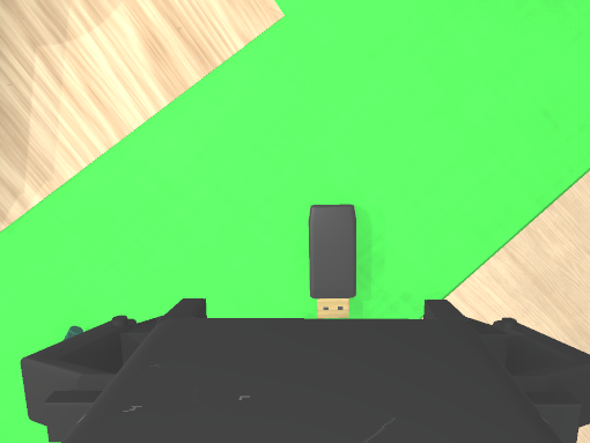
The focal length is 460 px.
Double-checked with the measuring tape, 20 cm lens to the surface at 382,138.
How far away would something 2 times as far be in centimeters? 40
